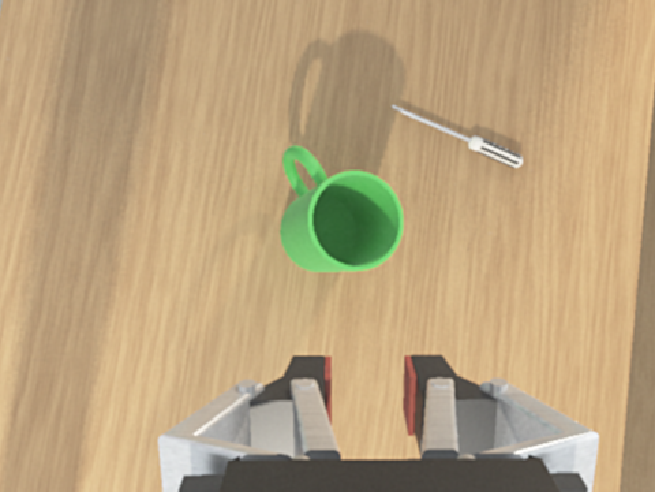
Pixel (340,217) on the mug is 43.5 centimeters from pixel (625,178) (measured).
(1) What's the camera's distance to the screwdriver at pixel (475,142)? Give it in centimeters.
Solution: The distance between the lens and the screwdriver at pixel (475,142) is 76.5 centimeters.
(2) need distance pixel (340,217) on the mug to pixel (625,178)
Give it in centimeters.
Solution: The direct distance between pixel (340,217) on the mug and pixel (625,178) works out to 43.5 centimeters.
